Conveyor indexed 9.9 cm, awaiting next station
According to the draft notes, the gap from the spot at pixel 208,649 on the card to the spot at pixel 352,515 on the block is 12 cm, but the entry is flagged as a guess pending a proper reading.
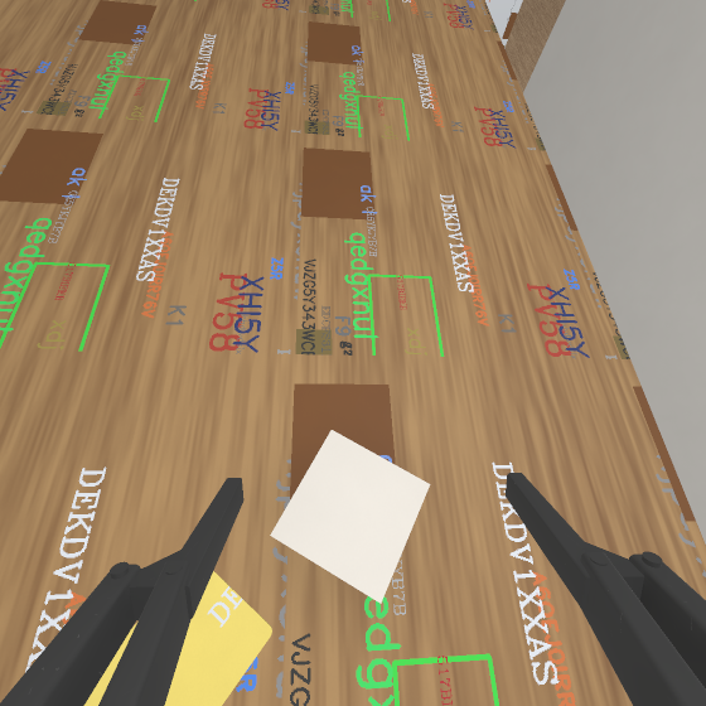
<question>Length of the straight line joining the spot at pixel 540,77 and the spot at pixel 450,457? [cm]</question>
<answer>88.2</answer>
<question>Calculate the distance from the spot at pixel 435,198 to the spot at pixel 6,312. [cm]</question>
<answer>33</answer>
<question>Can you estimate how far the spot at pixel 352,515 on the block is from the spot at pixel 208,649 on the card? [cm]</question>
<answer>9.8</answer>
